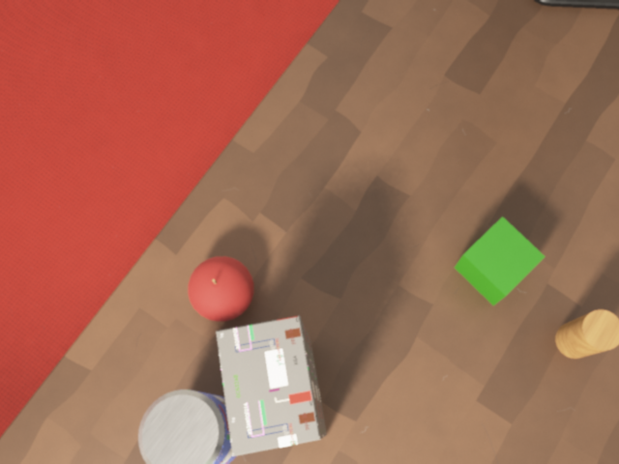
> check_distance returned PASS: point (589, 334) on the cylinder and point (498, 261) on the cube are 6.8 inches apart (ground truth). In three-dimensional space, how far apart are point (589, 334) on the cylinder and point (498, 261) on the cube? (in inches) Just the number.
6.8
